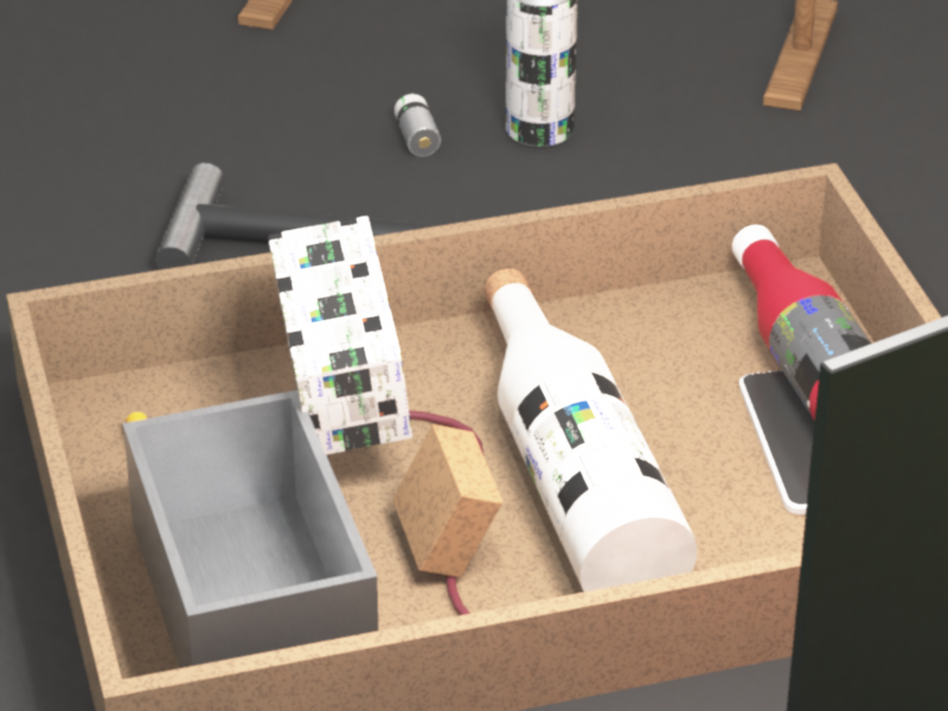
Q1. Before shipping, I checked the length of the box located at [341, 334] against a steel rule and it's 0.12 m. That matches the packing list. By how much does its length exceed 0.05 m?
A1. 0.07 m

